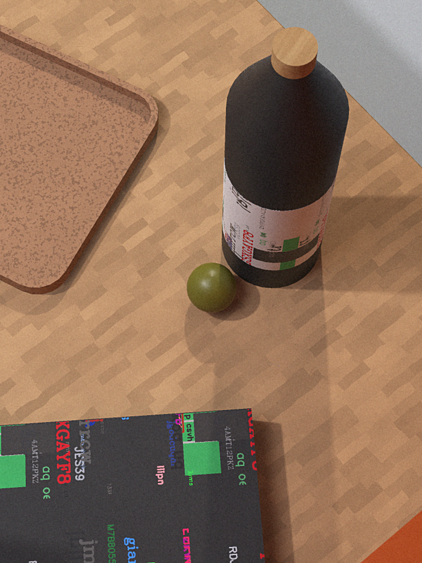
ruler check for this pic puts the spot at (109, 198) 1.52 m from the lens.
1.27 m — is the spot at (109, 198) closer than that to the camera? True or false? False.
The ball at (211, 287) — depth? 1.44 m.
